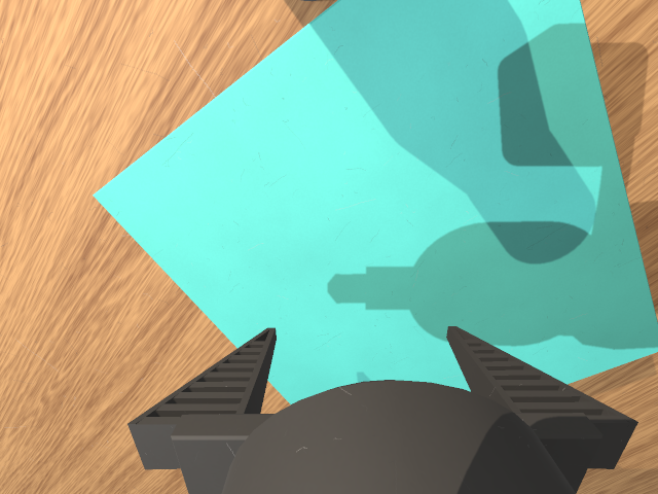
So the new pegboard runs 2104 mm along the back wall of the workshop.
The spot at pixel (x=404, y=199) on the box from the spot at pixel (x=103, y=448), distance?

315 mm

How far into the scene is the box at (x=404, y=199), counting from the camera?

123 mm

